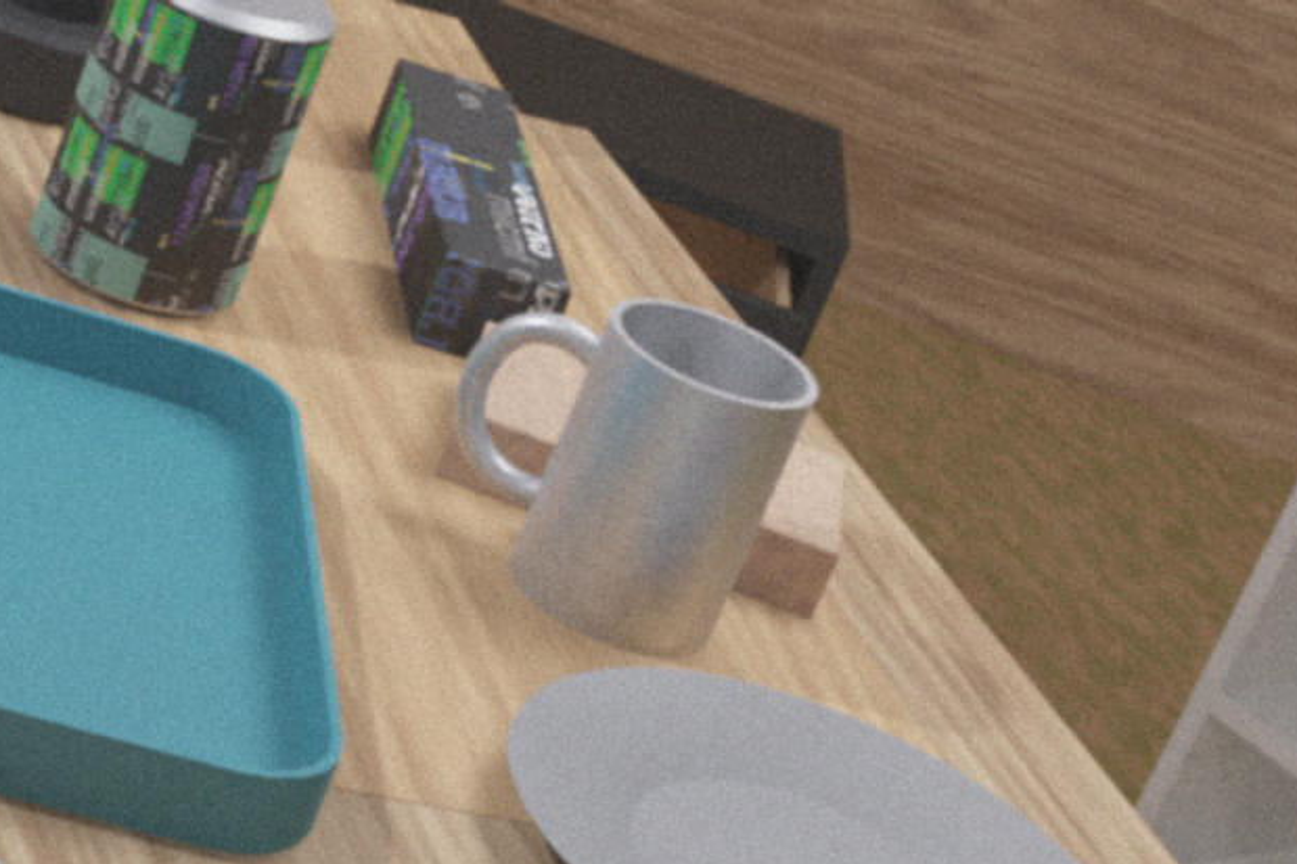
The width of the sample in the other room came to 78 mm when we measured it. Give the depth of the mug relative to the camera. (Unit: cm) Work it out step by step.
Actual size ~ 10.5 cm
Edges: (456, 389), (758, 522)
Size in the image = sqrt((758 - 456)**2 + (522 - 389)**2) = 330 px
Focal length ~ 3990 px
Distance = focal length * actual size / size in the image = 3990 * 10.5 / 330 = 127.0 cm
